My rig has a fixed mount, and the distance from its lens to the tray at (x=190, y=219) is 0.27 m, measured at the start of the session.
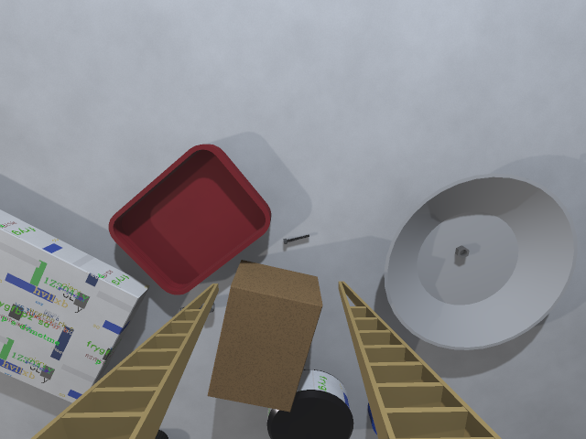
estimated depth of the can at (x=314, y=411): 0.287 m.
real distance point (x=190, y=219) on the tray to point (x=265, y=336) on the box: 0.119 m.
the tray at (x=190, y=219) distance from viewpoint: 0.27 m.
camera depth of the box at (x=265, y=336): 0.245 m.
